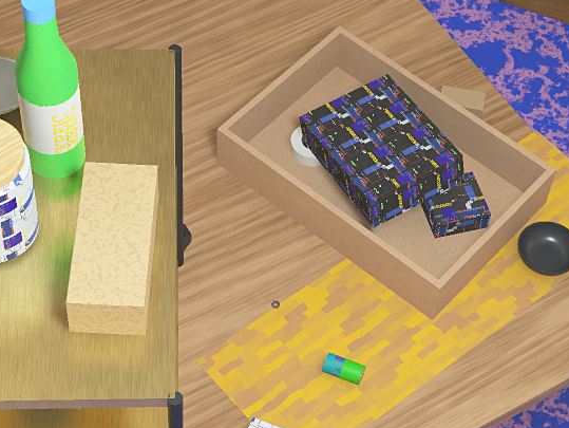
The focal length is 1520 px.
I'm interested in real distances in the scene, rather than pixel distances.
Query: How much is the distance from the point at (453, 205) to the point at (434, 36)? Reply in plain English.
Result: Measured in 3D, the distance from the point at (453, 205) to the point at (434, 36) is 34cm.
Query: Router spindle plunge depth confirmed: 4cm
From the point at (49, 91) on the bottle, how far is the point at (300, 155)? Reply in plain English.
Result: In the real scene, the point at (49, 91) on the bottle and the point at (300, 155) are separated by 70cm, point to point.
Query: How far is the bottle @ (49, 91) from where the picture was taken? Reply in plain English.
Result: The distance between the lens and the bottle @ (49, 91) is 145cm.
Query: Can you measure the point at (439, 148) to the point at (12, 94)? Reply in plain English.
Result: A straight line from the point at (439, 148) to the point at (12, 94) would be 62cm long.
